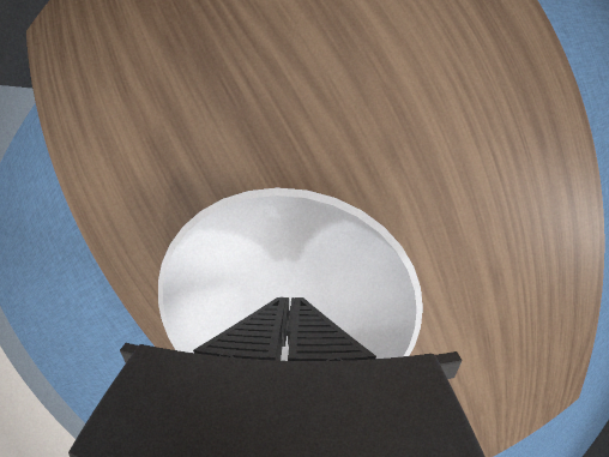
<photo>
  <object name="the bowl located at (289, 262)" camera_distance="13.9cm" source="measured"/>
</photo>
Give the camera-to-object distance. 13.9cm
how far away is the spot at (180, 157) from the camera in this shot 13.2cm
